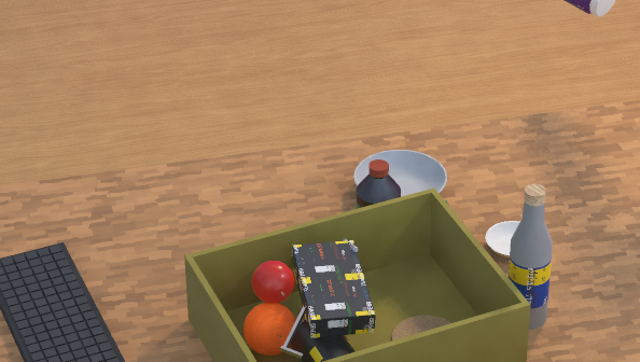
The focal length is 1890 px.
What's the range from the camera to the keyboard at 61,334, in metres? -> 2.74 m
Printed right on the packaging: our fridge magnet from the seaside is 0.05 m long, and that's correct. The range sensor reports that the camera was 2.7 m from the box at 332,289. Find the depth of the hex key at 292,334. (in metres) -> 2.64 m
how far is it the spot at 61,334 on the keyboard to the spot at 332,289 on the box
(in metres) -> 0.41 m
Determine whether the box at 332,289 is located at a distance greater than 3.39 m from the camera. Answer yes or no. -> No
